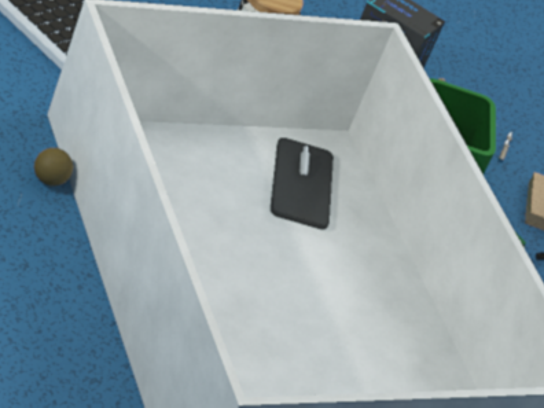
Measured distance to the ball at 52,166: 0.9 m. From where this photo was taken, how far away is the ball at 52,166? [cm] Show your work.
Depth ≈ 90.0 cm (from the question)
Answer: 90.0 cm
